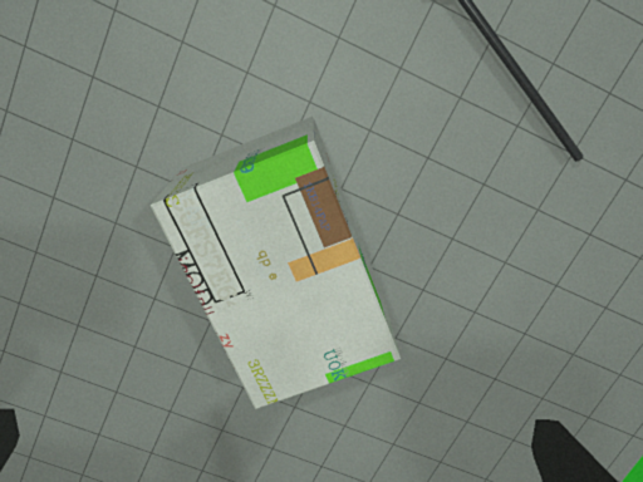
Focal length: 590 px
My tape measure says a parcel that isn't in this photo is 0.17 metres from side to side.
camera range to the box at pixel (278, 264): 0.18 metres
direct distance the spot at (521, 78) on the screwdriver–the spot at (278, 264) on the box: 0.1 metres
